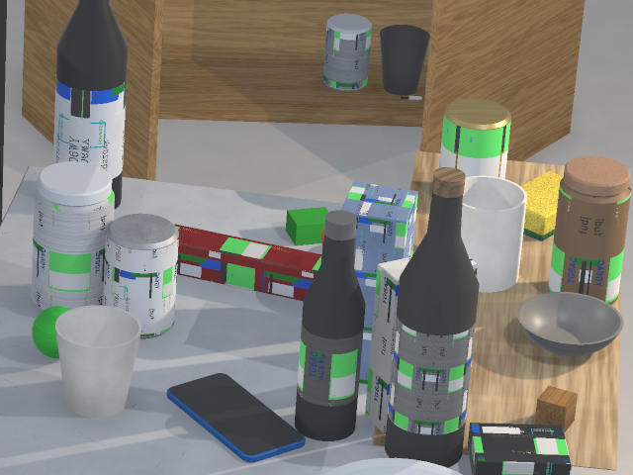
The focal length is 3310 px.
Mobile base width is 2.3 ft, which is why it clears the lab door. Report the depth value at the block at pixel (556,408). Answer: That's 10.7 ft.
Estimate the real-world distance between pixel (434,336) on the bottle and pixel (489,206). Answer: I get 1.5 ft.
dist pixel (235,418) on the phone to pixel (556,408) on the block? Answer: I'd say 1 ft.
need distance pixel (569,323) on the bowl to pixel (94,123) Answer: The distance is about 1.8 ft.
